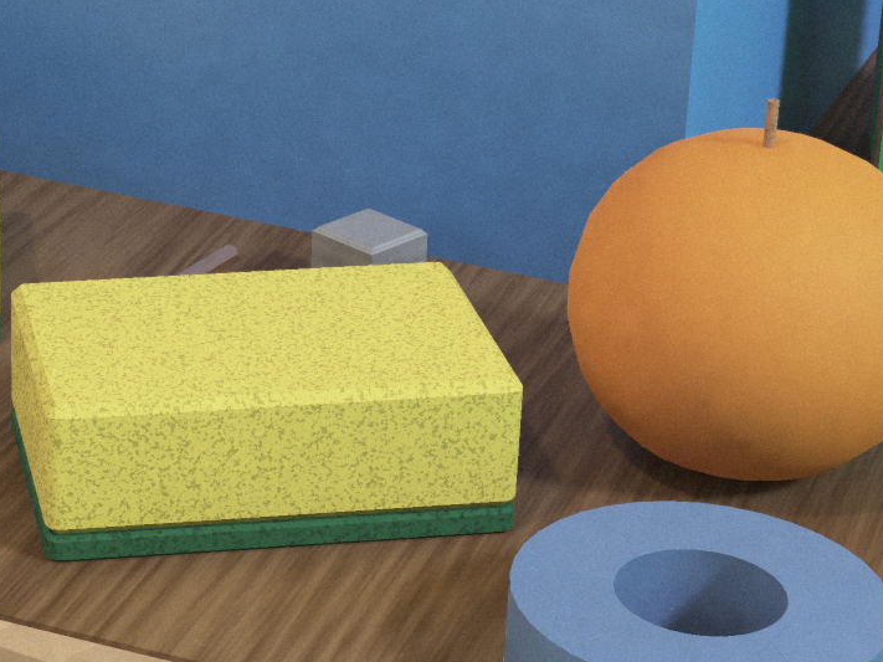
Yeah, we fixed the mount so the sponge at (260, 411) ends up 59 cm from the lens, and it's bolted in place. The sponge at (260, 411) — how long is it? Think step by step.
Depth = 59.0 cm (from the question)
Edges: (11, 424), (521, 397)
Apparent span = √((521 - 11)² + (424 - 397)²) = 511 px
Focal length ≈ 2920 px
Real span = depth × apparent span / focal length = 59.0 × 511 / 2920 = 10.3 cm
